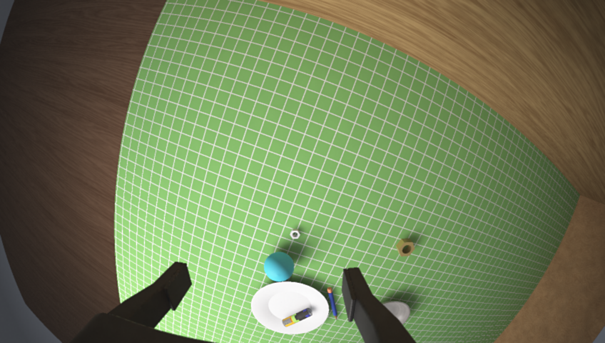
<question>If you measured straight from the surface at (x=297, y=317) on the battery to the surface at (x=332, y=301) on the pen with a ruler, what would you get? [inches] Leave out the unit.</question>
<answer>3.4</answer>
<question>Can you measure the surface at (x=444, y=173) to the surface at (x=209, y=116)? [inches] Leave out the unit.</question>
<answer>17.9</answer>
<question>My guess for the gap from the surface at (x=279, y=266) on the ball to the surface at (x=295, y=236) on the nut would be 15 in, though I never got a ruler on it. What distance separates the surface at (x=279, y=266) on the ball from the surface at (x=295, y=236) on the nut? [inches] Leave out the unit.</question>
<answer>2.6</answer>
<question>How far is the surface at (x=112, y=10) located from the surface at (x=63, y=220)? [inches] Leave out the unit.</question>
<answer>64.6</answer>
